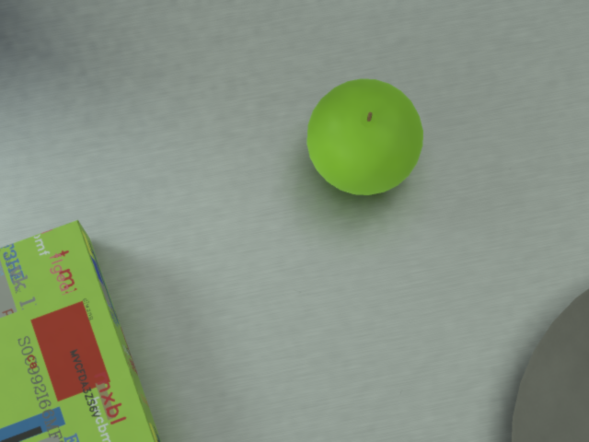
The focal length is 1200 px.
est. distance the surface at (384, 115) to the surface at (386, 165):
3 centimetres
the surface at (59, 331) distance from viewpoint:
70.3 centimetres
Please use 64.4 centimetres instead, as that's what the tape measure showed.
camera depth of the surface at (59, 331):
64.4 centimetres
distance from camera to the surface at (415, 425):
68.1 centimetres
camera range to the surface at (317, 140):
67.2 centimetres
